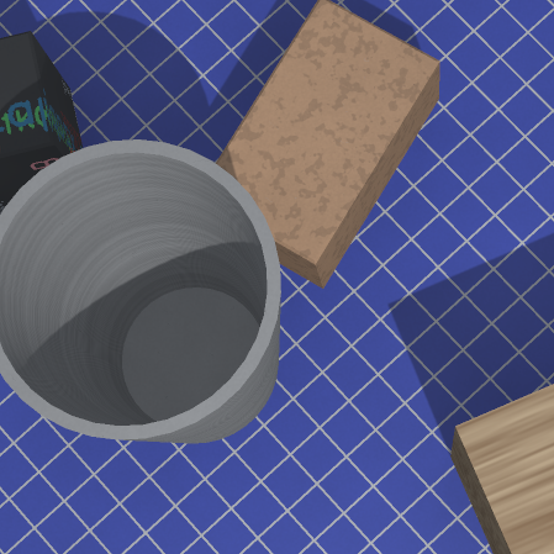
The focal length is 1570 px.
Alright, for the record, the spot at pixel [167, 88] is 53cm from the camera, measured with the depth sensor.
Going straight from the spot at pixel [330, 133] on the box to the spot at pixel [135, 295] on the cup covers 8cm.
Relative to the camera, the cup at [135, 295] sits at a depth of 50cm.
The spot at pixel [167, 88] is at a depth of 53cm.
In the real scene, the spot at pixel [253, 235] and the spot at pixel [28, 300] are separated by 7cm, point to point.
